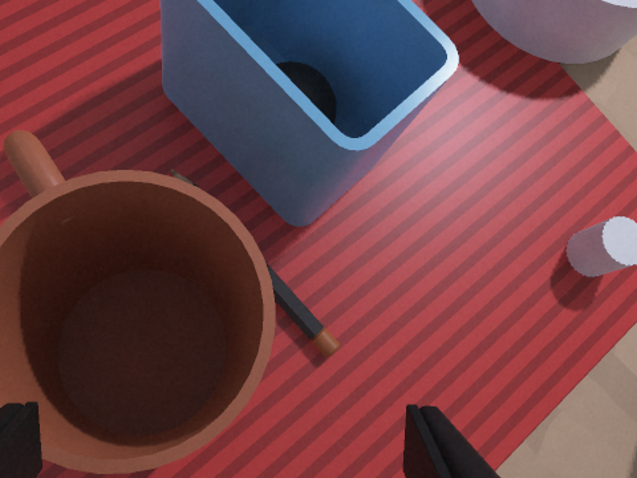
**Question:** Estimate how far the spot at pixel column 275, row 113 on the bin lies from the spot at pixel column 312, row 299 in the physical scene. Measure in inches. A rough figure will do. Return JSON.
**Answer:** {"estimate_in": 4}

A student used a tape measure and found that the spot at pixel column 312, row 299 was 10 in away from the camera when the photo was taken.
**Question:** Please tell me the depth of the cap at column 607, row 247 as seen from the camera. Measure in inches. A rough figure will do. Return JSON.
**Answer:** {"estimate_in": 10}

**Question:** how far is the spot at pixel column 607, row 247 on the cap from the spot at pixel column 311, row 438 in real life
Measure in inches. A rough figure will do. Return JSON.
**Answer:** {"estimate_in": 6}

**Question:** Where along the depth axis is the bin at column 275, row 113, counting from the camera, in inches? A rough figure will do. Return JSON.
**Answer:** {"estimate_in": 8}

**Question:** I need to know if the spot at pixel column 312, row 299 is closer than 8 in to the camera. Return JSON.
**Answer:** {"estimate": false}

